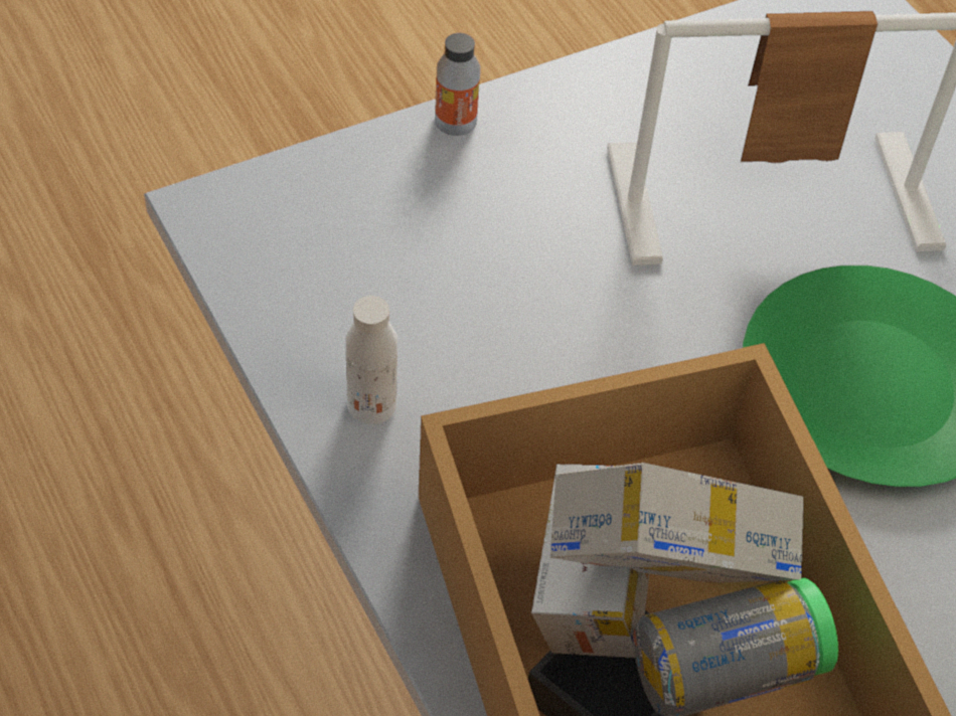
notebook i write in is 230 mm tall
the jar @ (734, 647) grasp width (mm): 74
